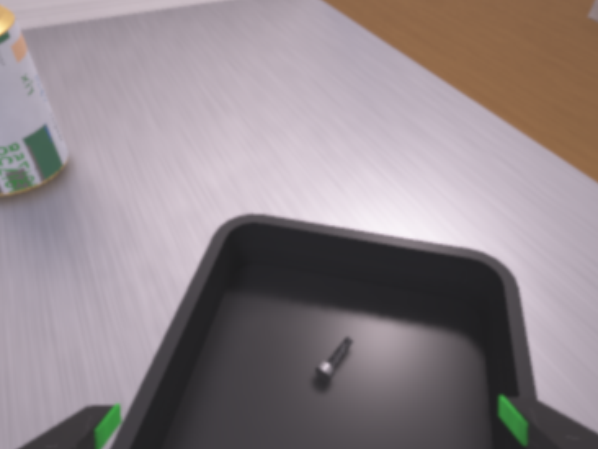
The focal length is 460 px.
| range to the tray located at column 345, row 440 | 209 millimetres |
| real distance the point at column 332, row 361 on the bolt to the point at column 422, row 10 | 2446 millimetres |
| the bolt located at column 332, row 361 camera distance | 229 millimetres |
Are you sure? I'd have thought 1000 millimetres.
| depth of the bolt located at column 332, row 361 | 229 millimetres |
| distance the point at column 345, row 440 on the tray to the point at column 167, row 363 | 88 millimetres |
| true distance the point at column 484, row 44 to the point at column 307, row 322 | 2127 millimetres |
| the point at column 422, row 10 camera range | 2310 millimetres |
